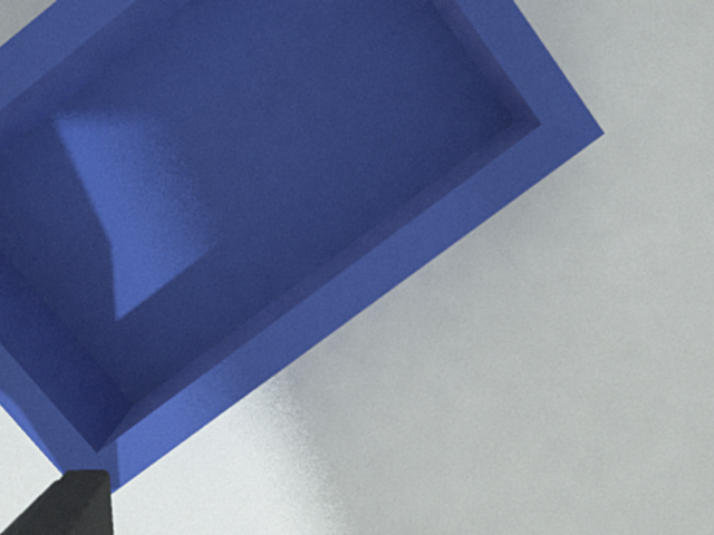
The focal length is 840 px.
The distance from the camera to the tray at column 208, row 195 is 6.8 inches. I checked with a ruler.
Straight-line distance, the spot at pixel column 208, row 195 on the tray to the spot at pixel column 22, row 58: 1.7 inches.
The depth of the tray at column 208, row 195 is 6.8 inches.
